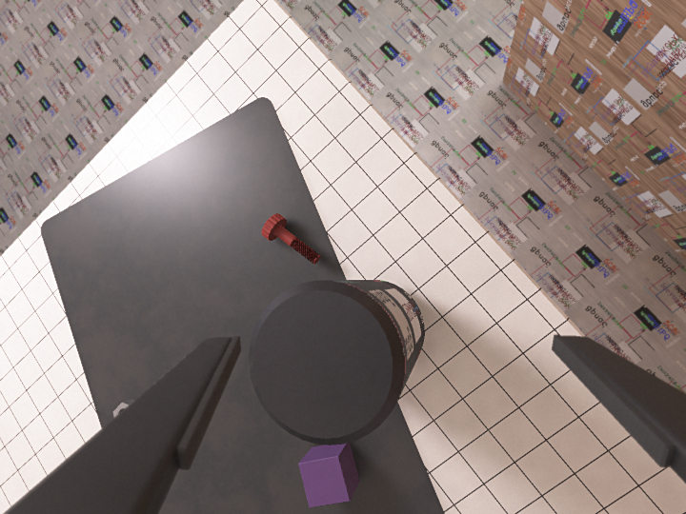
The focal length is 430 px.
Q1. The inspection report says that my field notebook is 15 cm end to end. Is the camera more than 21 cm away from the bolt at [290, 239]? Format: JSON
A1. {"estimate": true}

